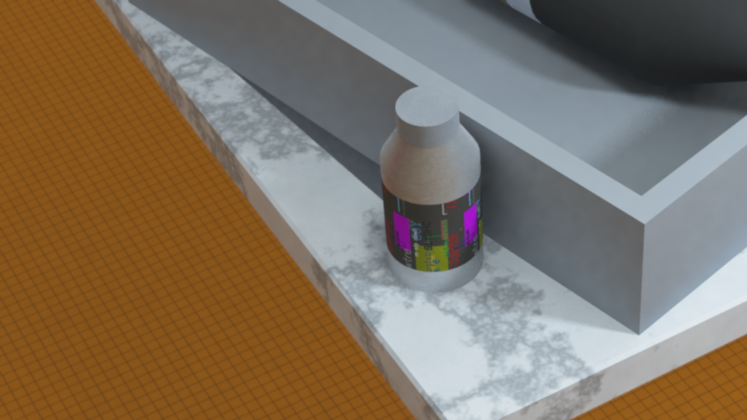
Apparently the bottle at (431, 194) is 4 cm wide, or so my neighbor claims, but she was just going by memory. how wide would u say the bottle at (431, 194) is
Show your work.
Distance ≈ 92.1 cm
Edge pixels: (382, 191), (481, 187)
Apparent size = sqrt((481 - 382)^2 + (191 - 187)^2) = 99 px
Focal length ≈ 1900 px
Physical size = distance * apparent size / focal length = 92.1 * 99 / 1900 = 4.8 cm
